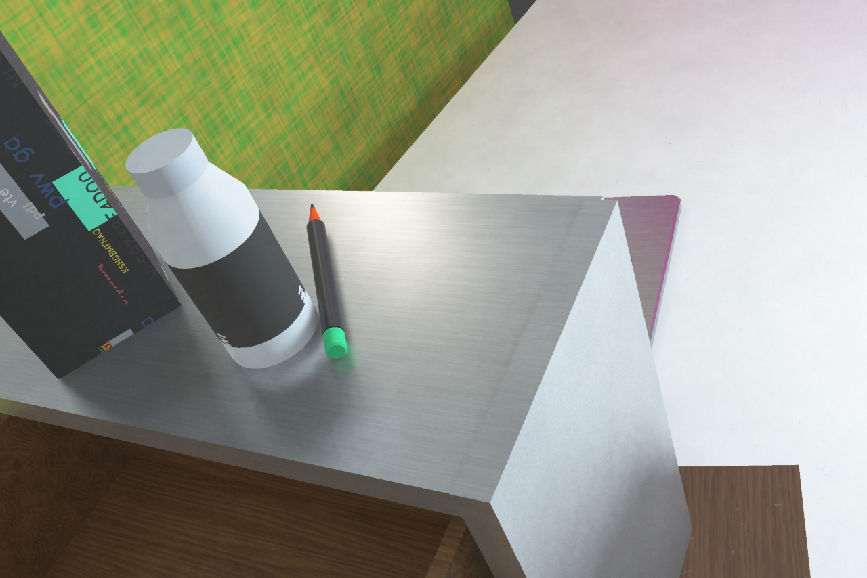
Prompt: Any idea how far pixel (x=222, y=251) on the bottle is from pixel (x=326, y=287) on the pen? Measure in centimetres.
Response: Approximately 6.9 cm.

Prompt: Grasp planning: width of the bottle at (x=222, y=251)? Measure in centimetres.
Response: Approximately 4.5 cm.

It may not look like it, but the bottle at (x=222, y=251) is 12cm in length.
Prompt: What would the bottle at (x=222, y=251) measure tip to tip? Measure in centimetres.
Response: 12 cm.

